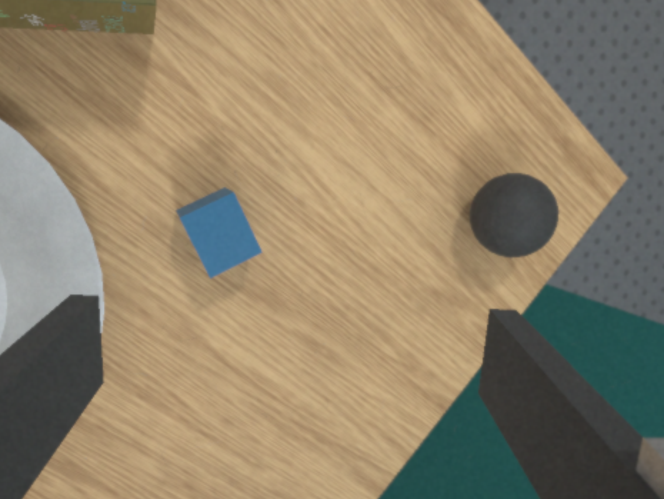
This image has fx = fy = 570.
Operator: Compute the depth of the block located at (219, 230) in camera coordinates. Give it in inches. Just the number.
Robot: 12.2
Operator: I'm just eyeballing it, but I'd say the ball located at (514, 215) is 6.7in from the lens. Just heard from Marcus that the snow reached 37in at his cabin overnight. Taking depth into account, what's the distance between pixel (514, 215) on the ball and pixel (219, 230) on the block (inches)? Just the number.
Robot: 7
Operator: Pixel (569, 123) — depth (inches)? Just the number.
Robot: 16.2
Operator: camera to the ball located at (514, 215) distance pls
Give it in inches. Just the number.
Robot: 13.8
